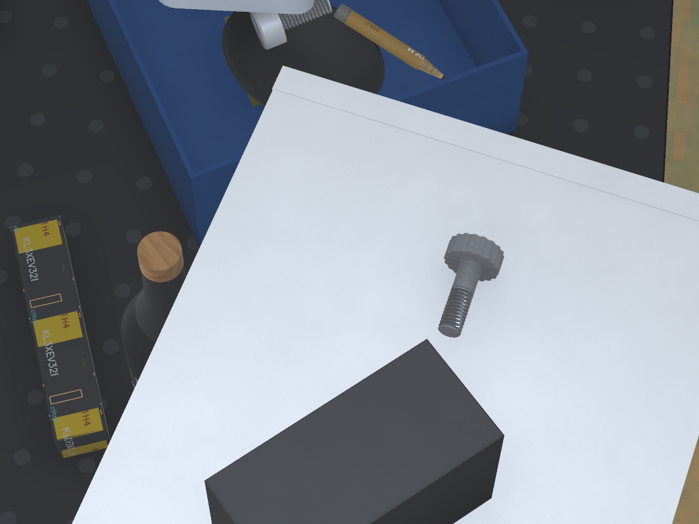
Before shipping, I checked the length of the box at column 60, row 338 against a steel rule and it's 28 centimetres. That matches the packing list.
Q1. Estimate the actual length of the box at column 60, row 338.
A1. You said it's 28 centimetres.

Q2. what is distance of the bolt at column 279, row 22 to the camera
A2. 213 centimetres.

